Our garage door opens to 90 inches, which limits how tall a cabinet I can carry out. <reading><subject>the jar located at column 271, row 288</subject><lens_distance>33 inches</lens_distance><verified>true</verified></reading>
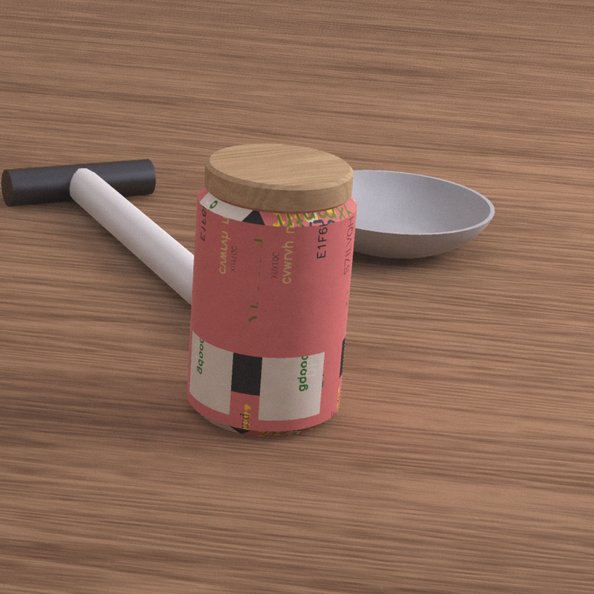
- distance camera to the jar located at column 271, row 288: 33 inches
